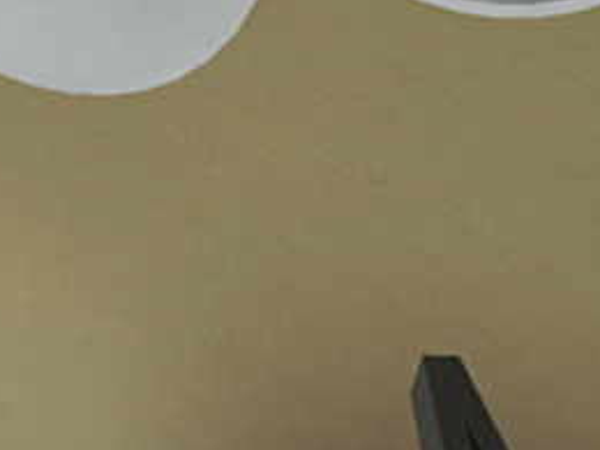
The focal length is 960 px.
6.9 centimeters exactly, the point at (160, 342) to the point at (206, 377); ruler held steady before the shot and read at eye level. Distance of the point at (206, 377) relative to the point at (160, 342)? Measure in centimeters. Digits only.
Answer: 6.9
